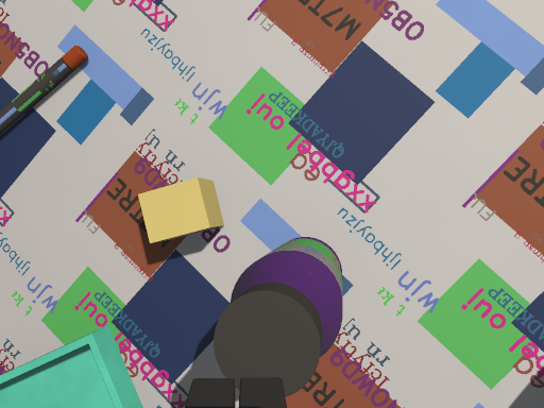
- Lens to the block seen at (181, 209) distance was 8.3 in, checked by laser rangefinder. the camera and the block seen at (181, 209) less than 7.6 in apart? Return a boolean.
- False
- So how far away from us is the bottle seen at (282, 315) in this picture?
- The camera is 4.2 in from the bottle seen at (282, 315).
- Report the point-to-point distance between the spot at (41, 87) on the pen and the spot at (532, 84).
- 10.3 in
